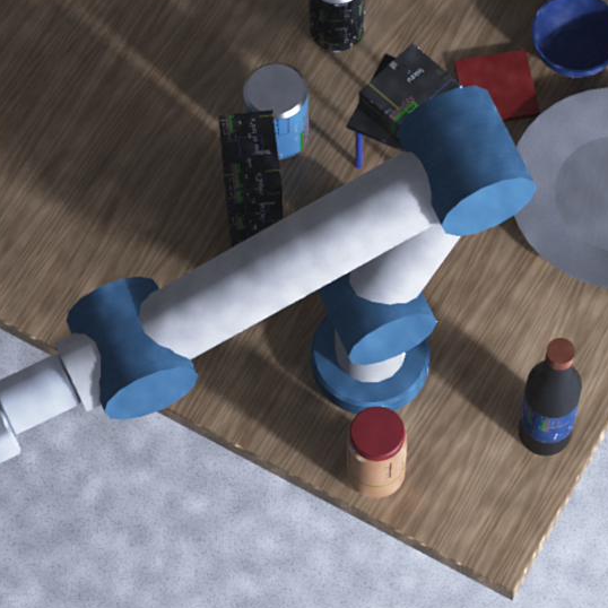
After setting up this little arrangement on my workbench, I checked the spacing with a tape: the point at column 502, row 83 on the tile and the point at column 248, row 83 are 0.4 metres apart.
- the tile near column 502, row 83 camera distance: 3.96 metres
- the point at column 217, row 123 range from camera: 3.95 metres
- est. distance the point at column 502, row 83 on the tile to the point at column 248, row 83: 0.4 metres
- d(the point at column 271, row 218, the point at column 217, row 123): 0.27 metres
